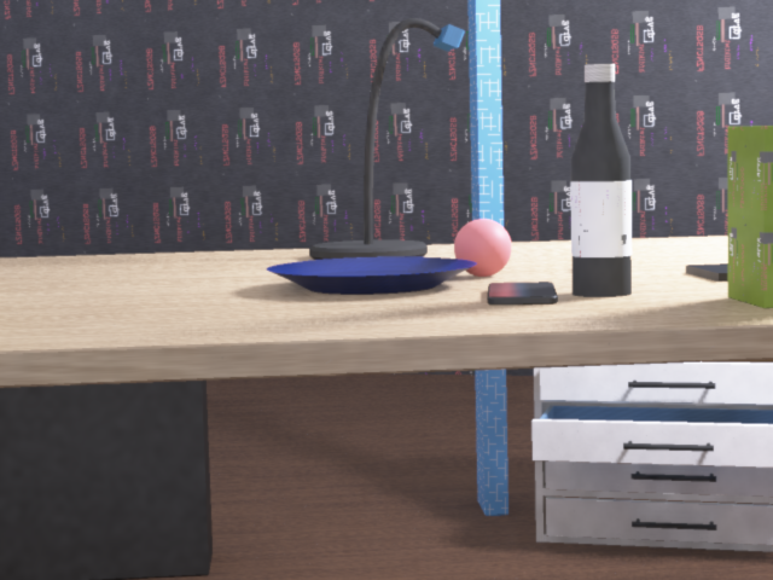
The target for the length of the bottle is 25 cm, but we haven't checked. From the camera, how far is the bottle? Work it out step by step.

Physical size: about 23.0 cm
Opposite edges: (599, 64), (602, 296)
Apparent size = sqrt((602 - 599)^2 + (296 - 64)^2) = 232 px
Focal length: about 1480 px
Depth = focal length * physical size / apparent size = 1480 * 23.0 / 232 = 146.7 cm
